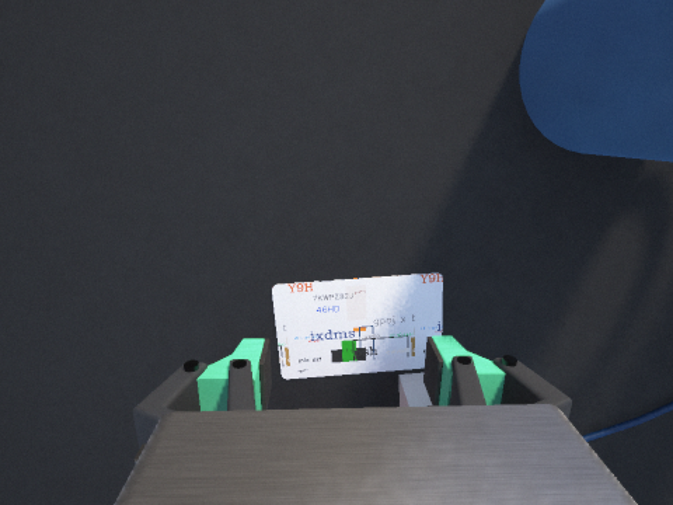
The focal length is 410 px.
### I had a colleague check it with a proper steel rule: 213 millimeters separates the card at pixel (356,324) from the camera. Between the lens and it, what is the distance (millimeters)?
213 millimeters

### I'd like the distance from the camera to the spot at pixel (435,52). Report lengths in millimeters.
178 millimeters

